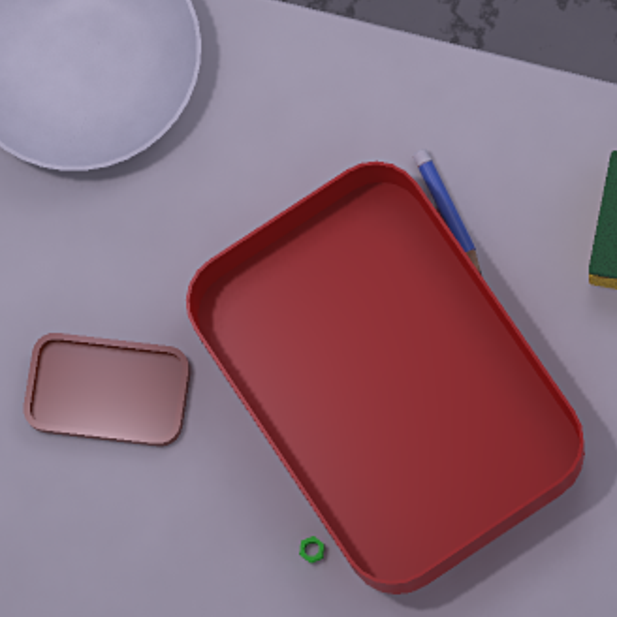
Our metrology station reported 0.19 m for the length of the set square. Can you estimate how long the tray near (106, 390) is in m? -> 0.11 m
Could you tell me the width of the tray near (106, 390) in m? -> 0.07 m
